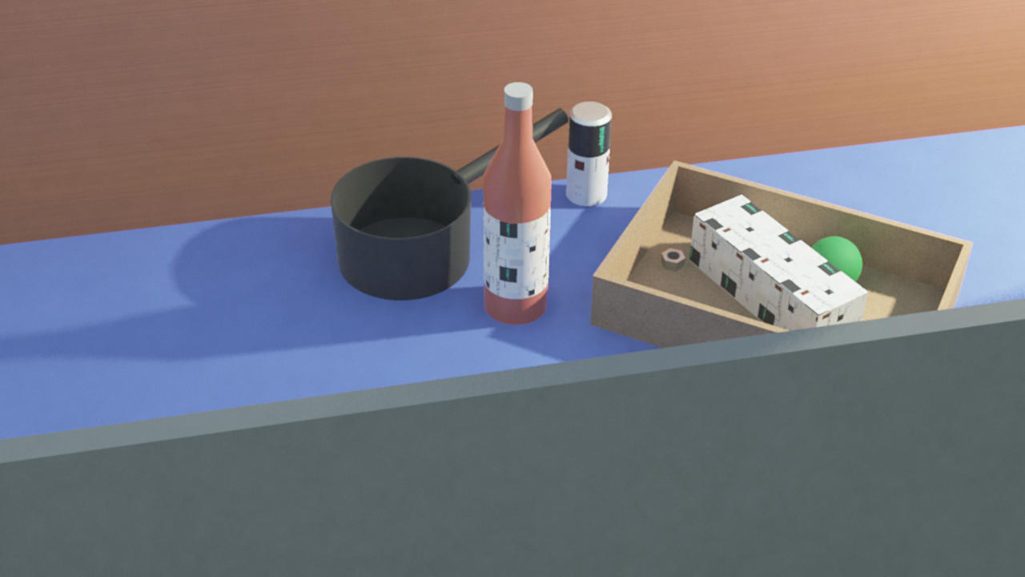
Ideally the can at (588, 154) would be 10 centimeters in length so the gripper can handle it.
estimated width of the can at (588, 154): 5 centimeters
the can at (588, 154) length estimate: 14 centimeters
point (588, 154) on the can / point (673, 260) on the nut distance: 18 centimeters
